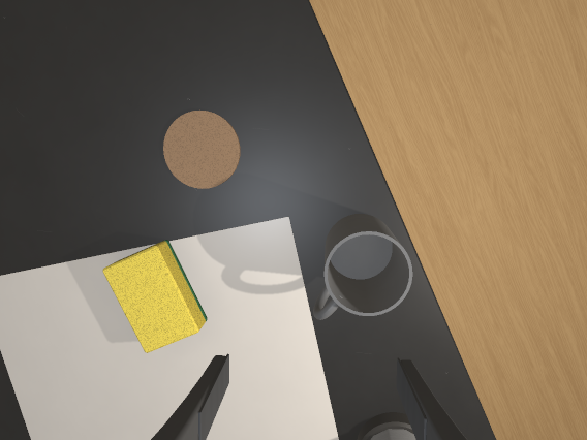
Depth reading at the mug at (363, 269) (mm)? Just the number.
465

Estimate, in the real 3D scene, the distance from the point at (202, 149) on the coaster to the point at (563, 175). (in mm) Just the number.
1134

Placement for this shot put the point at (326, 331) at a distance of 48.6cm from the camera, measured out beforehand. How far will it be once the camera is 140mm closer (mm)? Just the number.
346

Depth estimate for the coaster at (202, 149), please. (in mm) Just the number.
458

